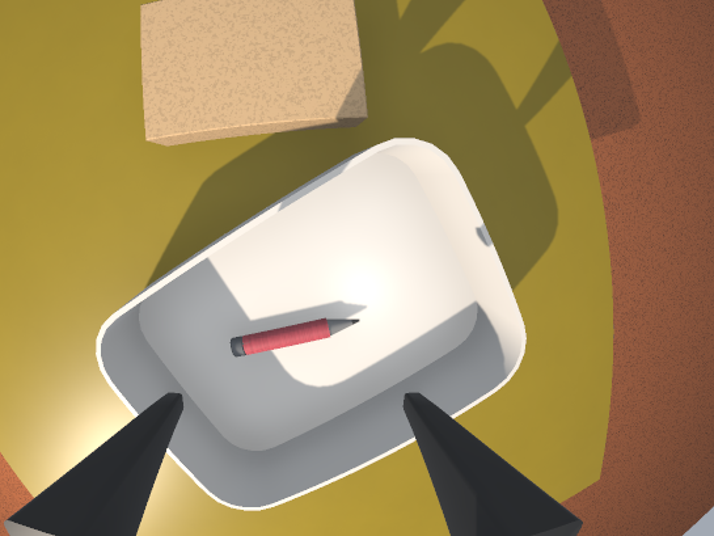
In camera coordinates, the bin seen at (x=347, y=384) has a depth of 0.287m.
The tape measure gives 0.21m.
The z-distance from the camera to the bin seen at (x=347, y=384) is 0.21m.
